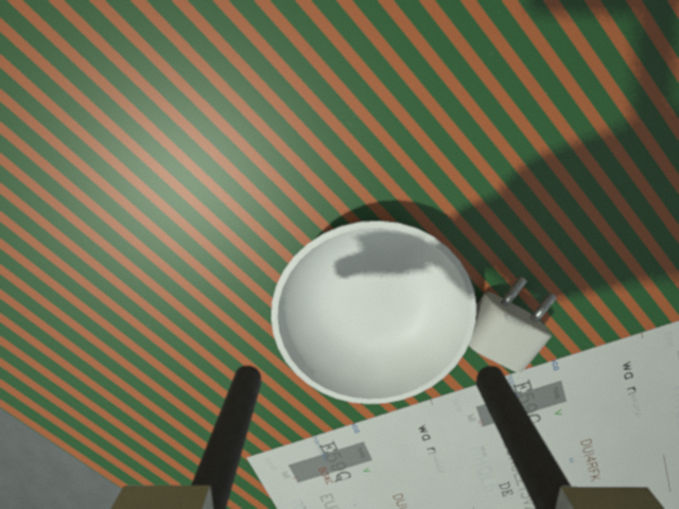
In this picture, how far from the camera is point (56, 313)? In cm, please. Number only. 23.9
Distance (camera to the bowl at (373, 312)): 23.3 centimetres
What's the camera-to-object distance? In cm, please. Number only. 23.3
